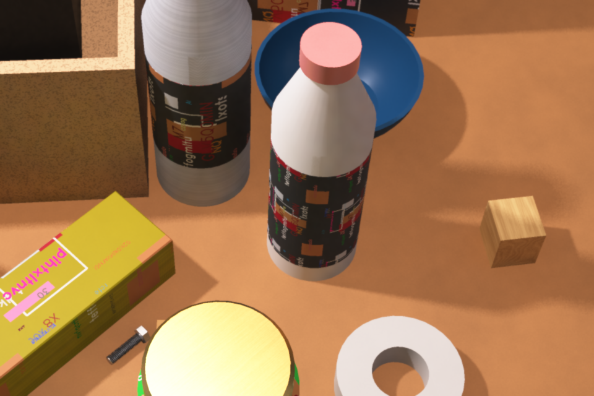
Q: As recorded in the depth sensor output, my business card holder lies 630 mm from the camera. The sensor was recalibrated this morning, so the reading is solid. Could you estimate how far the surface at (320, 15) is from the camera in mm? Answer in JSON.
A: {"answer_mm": 754}
